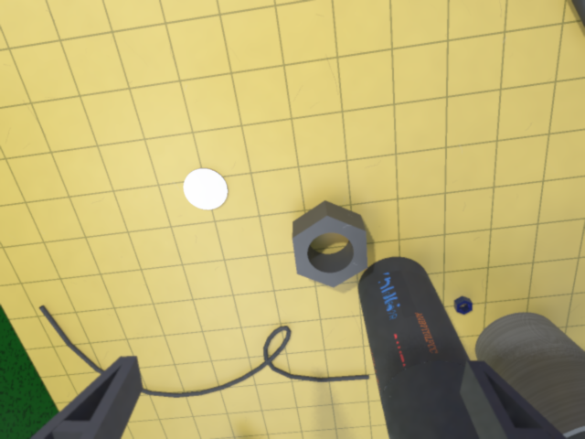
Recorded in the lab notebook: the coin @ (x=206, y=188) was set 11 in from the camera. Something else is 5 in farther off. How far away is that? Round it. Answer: It works out to 16 in.
